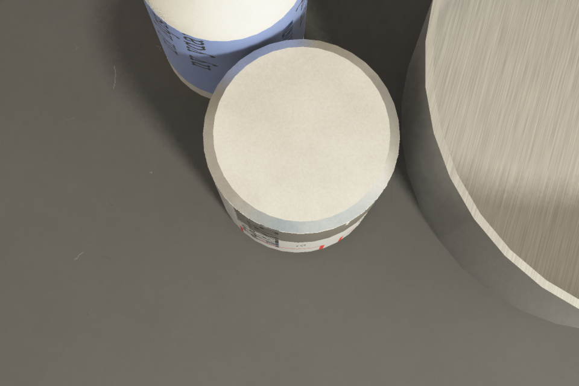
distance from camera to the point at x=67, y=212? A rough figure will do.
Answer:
It's roughly 0.54 m from the lens.
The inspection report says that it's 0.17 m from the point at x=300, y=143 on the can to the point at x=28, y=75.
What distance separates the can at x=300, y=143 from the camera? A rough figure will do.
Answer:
0.42 m from the camera.
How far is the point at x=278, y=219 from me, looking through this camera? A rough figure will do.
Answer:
It's 0.42 m away.
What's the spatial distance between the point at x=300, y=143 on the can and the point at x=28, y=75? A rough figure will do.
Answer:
0.17 m, as you mentioned.
